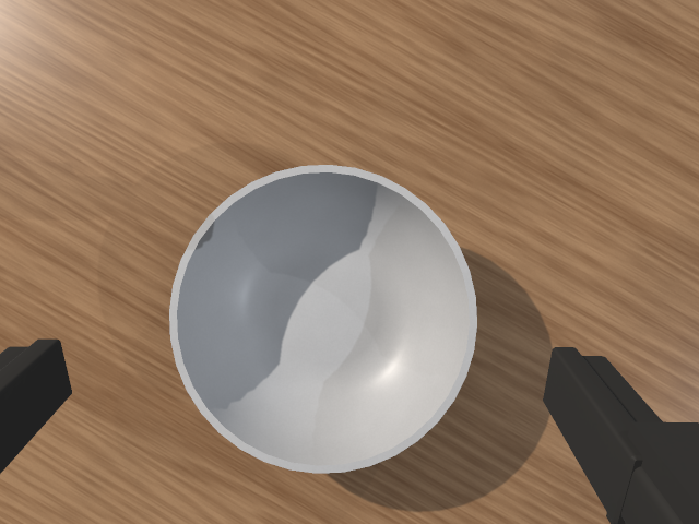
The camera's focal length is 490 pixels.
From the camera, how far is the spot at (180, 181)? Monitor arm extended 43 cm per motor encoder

22.2 cm

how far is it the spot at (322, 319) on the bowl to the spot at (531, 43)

15.7 cm

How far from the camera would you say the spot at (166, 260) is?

22.2 cm

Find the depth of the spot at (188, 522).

21.9 cm

